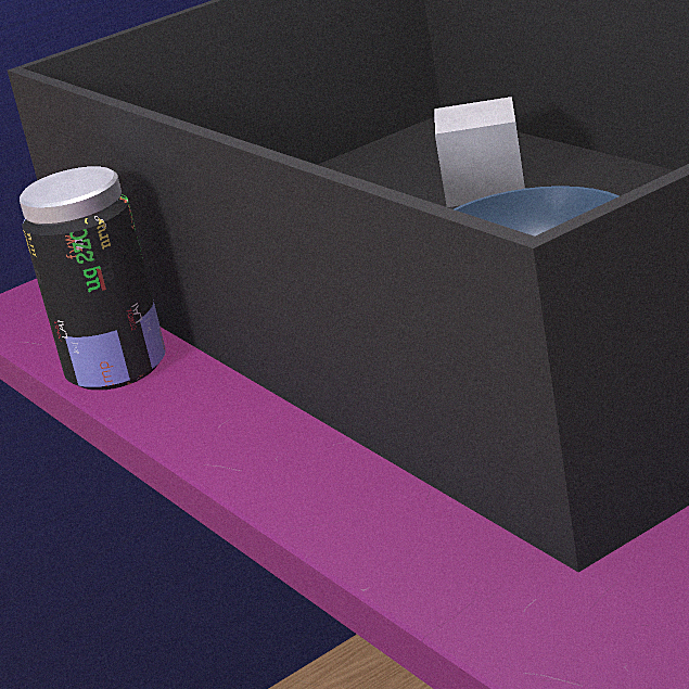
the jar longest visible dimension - 14.6 centimetres
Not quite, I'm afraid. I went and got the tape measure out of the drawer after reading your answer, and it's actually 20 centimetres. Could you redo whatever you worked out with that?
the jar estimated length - 20 centimetres
